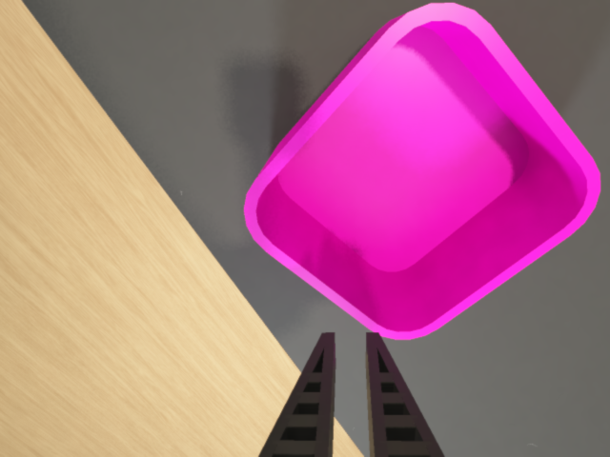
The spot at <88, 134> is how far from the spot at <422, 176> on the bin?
approx. 1016 millimeters
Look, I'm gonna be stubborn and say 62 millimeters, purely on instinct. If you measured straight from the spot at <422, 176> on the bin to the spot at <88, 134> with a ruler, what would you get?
approx. 1016 millimeters
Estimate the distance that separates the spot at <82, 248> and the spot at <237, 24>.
approx. 1164 millimeters
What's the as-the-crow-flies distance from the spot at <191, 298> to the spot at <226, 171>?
approx. 1059 millimeters
